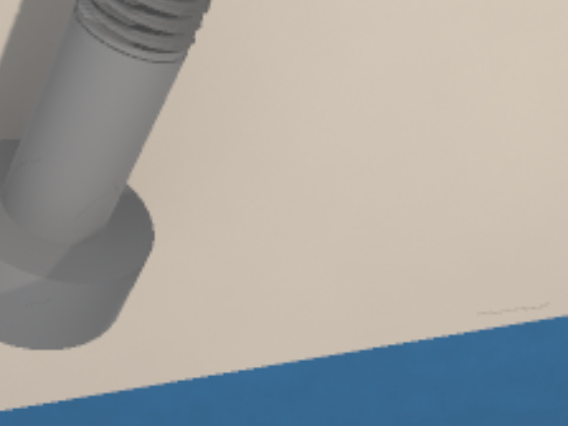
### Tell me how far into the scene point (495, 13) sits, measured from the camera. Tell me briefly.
About 175 millimeters from the camera.

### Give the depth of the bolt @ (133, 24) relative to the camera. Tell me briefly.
Roughly 138 millimeters from the viewpoint.

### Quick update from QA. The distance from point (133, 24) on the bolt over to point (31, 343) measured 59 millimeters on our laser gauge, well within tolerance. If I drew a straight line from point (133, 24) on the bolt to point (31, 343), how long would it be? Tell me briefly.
I get 59 millimeters.

